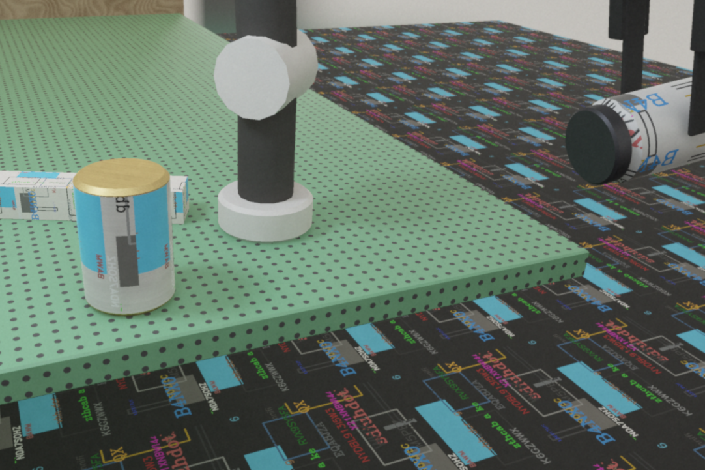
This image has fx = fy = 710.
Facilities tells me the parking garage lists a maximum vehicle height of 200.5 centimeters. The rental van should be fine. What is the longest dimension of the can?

It comes to about 12.6 centimeters.

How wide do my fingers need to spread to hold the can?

7.1 centimeters, roughly.

